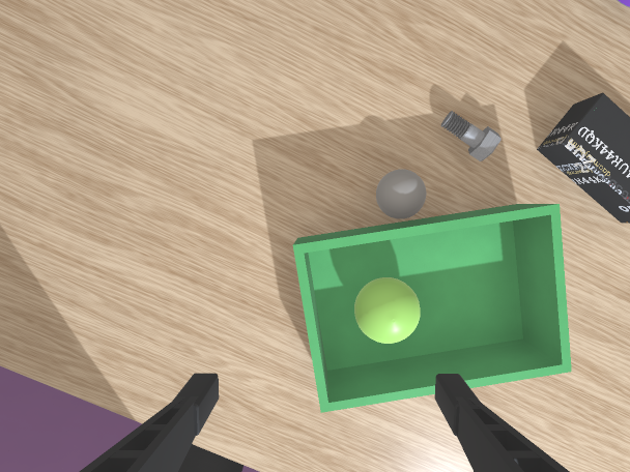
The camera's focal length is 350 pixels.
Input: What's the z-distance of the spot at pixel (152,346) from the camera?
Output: The depth at the spot at pixel (152,346) is 34.3 centimetres.
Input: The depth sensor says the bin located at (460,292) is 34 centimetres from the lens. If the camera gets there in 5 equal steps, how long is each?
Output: It works out to 6.8 centimetres.
